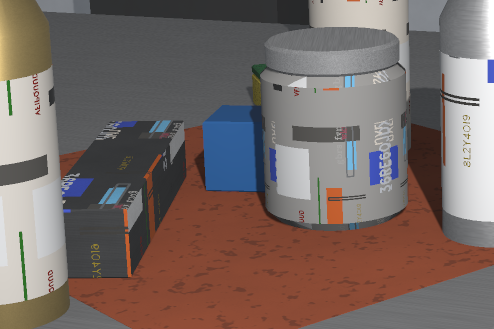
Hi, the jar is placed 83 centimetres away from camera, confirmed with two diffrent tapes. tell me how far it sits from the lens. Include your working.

Distance: about 83.0 cm (given)
No estimate is needed, so the answer is 83.0 cm.
